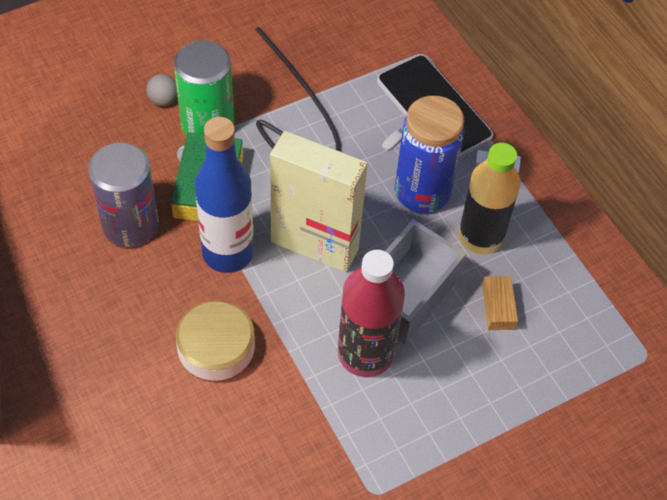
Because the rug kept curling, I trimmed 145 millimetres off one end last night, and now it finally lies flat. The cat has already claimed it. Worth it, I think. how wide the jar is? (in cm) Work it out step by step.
Depth ≈ 134.2 cm
Edges: (400, 148), (458, 160)
Size in pixels = √((458 − 400)² + (160 − 148)²) = 59 px
Focal length ≈ 1190 px
Real size = depth × size in pixels / focal length = 134.2 × 59 / 1190 = 6.7 cm
